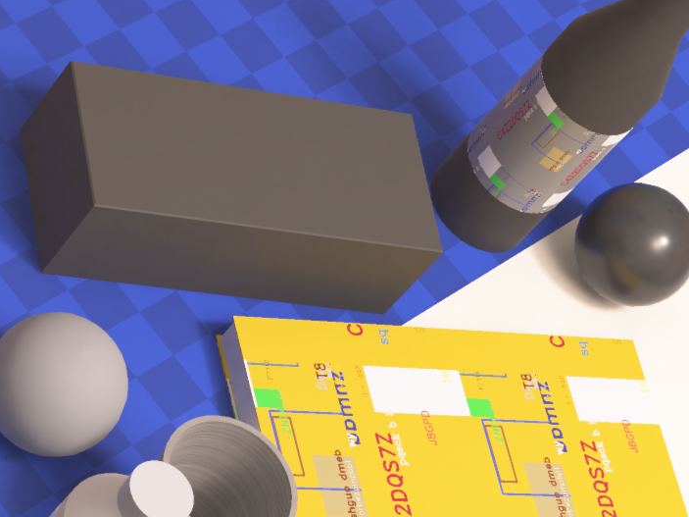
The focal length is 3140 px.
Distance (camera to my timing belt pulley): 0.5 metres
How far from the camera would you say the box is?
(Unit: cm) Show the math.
True size ≈ 10.3 cm
Edge pixels: (218, 293), (243, 88)
Size in pixels = √((243 − 218)² + (293 − 88)²) = 207 px
Distance from the camera = focal length × true size / size in pixels = 3140 × 10.3 / 207 = 156.2 cm
